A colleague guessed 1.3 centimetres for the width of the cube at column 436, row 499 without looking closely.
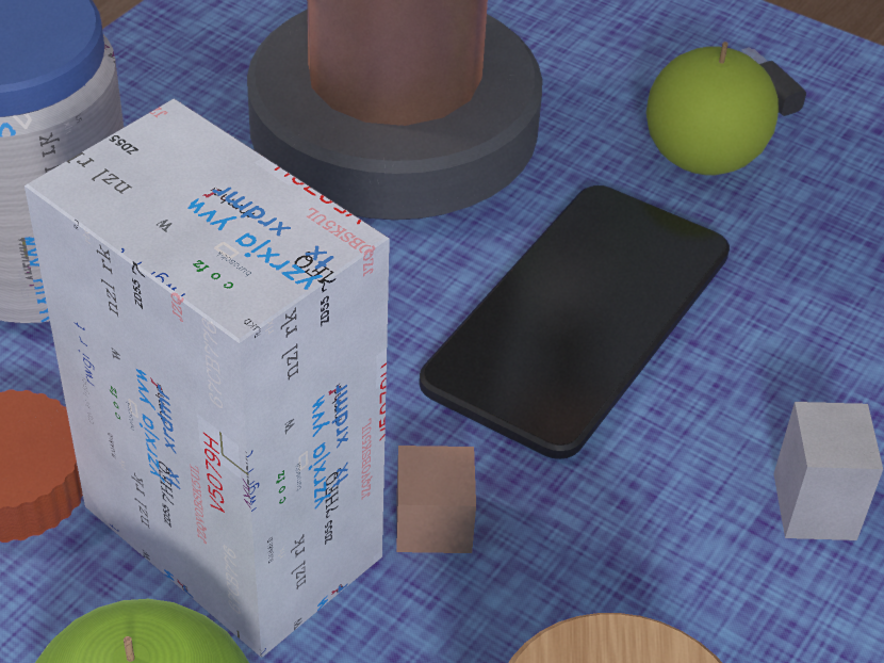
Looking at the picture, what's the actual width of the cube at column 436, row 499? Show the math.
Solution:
Distance: about 60.9 cm
Edge pixels: (398, 498), (475, 500)
Span in the image = sqrt((475 - 398)^2 + (500 - 498)^2) = 77 px
Focal length: about 1640 px
Real span = distance * span in the image / focal length = 60.9 * 77 / 1640 = 2.9 cm
